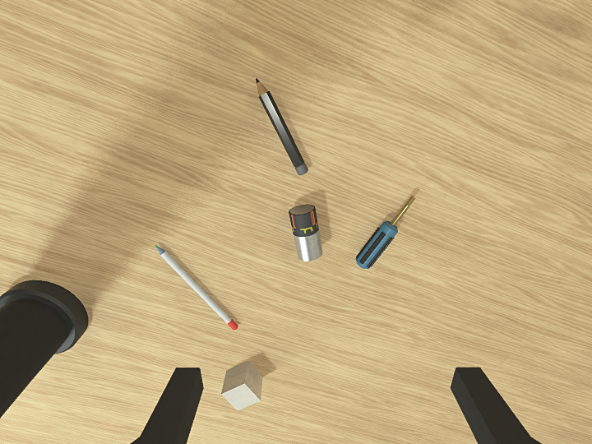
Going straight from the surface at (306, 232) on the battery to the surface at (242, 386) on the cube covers 20.5cm.
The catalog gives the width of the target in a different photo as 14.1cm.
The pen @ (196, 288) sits 34.5cm from the camera.
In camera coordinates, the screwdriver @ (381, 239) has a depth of 31.3cm.
